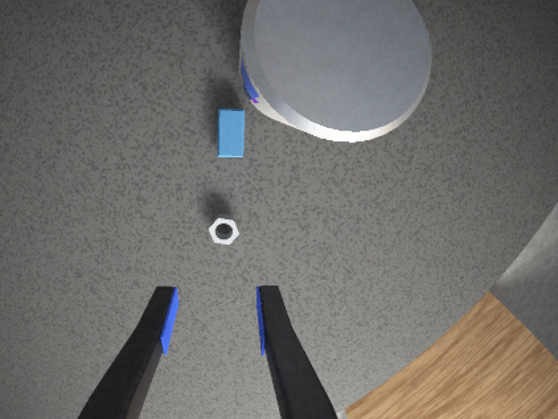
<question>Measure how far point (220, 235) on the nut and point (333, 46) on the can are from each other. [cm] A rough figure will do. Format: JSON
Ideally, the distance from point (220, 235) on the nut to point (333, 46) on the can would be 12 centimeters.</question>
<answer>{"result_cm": 16}</answer>
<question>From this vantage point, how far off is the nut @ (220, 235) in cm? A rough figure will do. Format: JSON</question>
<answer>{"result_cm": 23}</answer>
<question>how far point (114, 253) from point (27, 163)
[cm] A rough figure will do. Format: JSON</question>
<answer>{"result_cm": 11}</answer>
